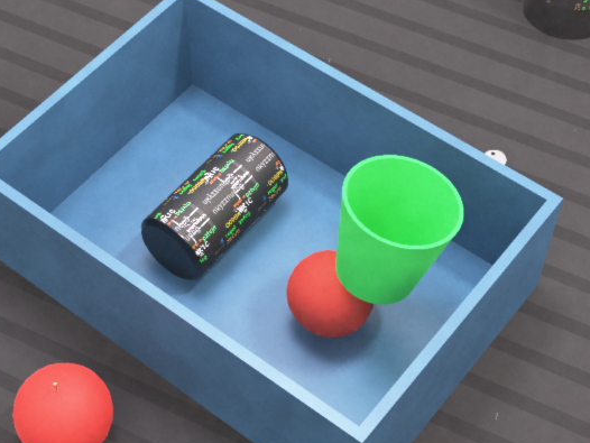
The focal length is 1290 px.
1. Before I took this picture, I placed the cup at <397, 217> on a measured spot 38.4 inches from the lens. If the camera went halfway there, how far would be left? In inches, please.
19.2
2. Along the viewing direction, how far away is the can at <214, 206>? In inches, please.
39.9
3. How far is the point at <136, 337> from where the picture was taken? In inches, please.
38.3
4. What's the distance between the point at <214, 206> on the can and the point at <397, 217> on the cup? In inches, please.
5.8
